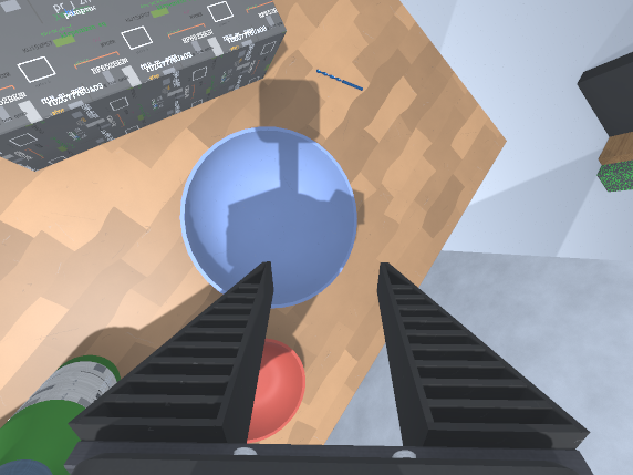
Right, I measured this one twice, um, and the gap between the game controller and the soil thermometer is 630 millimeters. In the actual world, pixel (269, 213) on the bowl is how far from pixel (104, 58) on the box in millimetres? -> 171
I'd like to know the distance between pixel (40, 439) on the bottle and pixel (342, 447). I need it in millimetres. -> 191
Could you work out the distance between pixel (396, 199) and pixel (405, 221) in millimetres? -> 30
